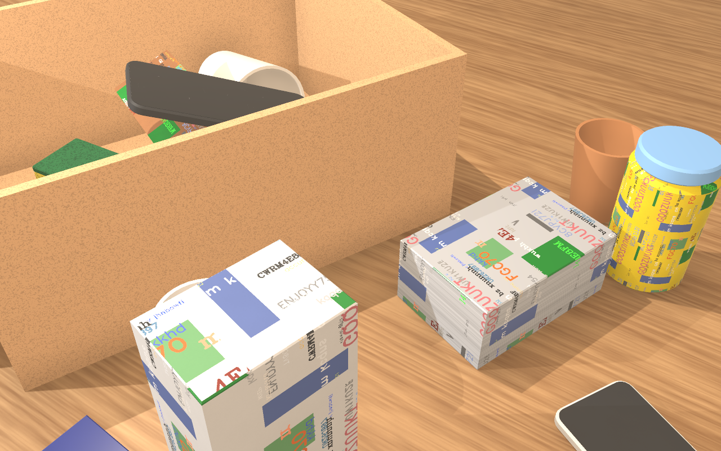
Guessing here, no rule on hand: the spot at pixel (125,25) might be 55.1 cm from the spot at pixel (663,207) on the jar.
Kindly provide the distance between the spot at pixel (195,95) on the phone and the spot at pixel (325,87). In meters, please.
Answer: 0.261 m
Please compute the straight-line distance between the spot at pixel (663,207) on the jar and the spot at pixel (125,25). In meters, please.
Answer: 0.535 m
